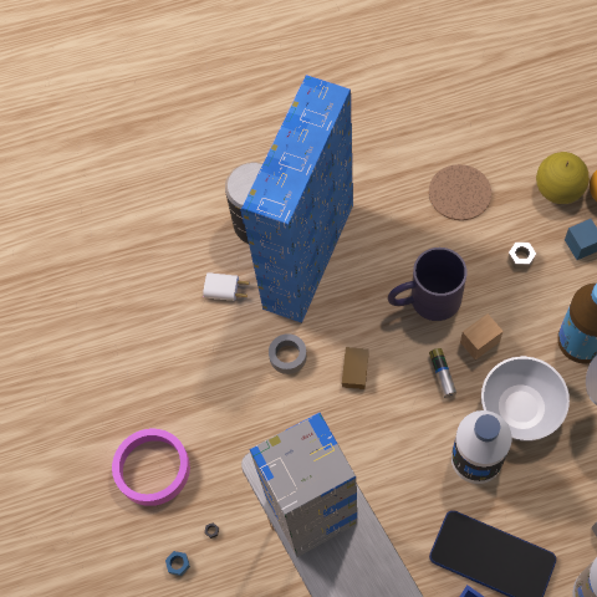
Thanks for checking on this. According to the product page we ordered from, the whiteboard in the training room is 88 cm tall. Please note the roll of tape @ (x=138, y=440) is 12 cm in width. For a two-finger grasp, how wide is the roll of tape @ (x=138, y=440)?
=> 12 cm.
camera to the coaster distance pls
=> 209 cm.
